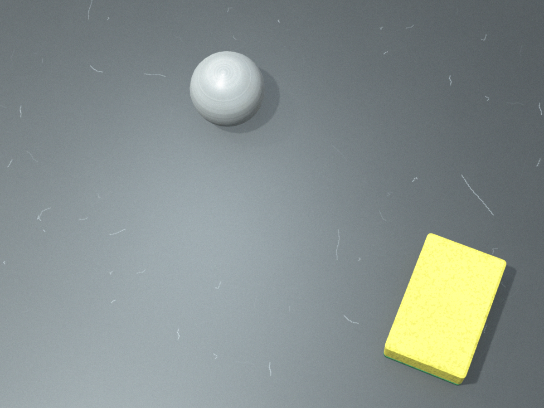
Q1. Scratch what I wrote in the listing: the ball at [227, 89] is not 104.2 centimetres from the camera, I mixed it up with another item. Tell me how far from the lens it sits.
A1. approximately 90.1 centimetres

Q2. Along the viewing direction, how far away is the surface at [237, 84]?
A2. approximately 90.3 centimetres

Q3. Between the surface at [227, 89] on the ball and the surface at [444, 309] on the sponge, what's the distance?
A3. approximately 26 centimetres

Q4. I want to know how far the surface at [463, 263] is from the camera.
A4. approximately 86.4 centimetres

